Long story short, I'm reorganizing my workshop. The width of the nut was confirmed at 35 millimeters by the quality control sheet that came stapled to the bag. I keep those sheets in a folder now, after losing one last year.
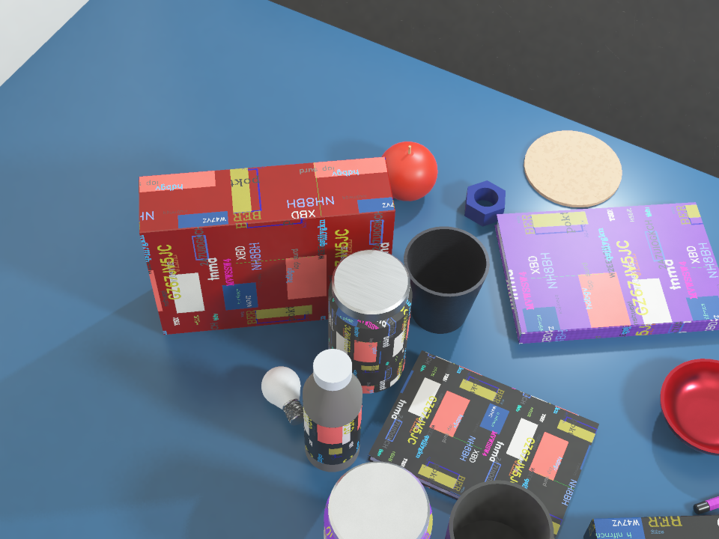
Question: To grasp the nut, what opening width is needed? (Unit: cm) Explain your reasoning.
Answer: Real size = 3.5 cm, as given
Answer: 3.5 cm
